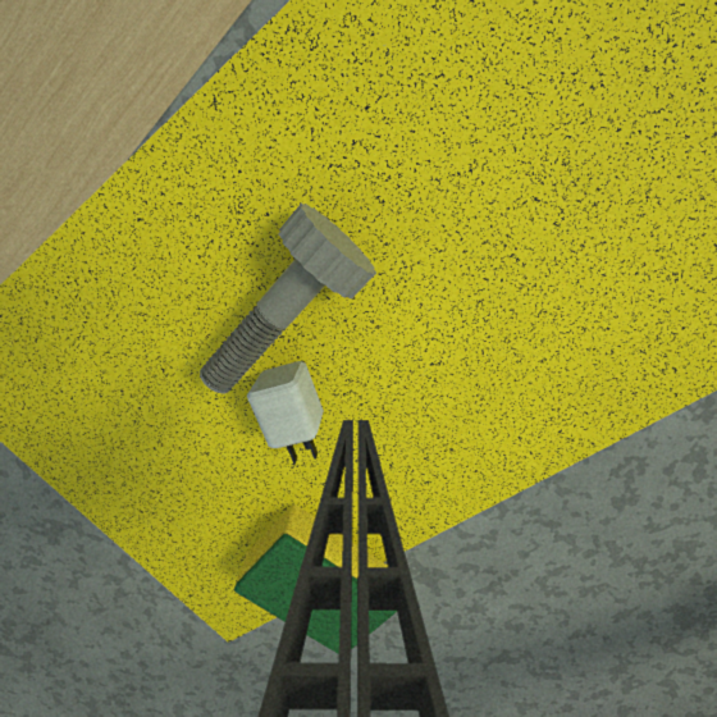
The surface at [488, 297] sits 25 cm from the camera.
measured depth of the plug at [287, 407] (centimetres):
24
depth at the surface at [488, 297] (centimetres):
25
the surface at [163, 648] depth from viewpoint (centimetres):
37
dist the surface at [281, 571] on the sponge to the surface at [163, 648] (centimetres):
17
